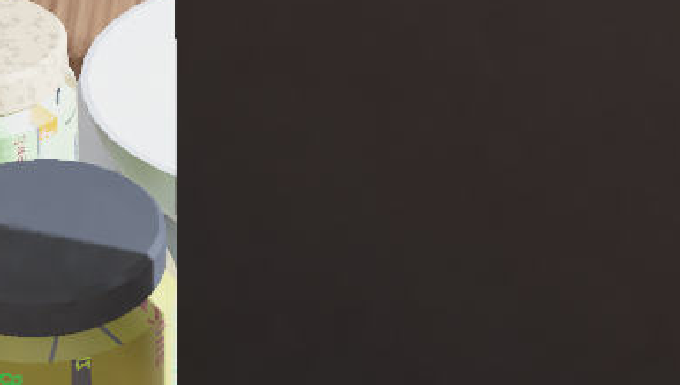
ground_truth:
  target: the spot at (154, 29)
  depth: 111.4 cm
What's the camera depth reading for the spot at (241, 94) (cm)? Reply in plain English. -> The distance from the camera to the spot at (241, 94) is 72.8 cm.
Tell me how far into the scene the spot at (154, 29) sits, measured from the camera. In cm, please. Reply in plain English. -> The spot at (154, 29) has a depth from the camera of 111.4 cm.
